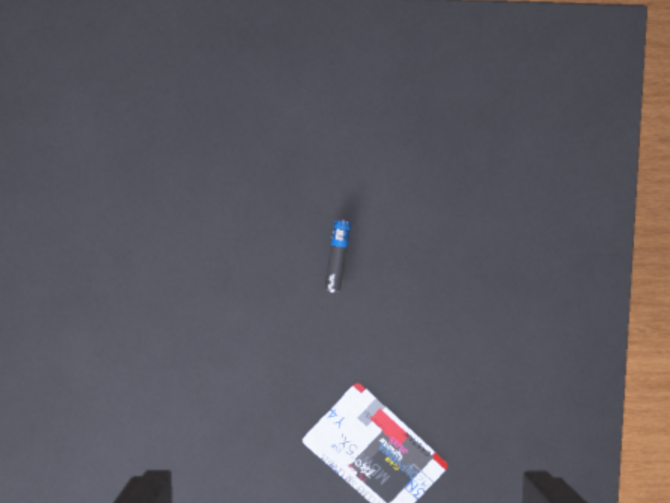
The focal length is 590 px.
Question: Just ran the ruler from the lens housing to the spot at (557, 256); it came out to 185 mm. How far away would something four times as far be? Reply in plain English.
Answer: That comes to 740 mm.

